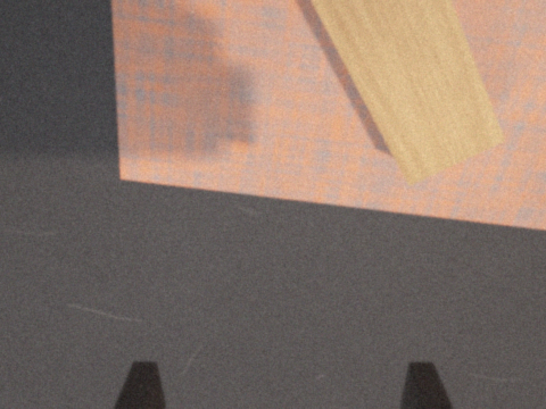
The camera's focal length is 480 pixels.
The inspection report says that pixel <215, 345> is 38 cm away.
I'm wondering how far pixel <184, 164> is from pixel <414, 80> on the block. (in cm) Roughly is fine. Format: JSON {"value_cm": 14}
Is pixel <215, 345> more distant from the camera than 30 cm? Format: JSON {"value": true}
